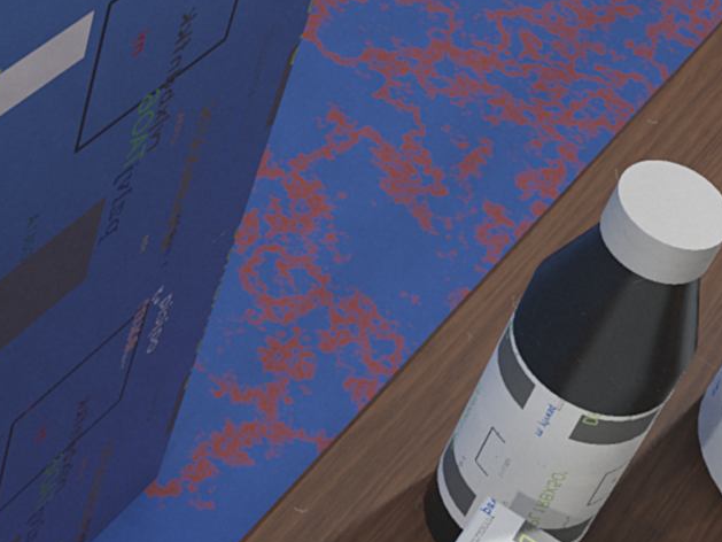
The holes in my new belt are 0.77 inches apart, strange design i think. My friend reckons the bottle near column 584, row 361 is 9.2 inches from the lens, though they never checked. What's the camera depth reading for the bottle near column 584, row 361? 19.1 inches.
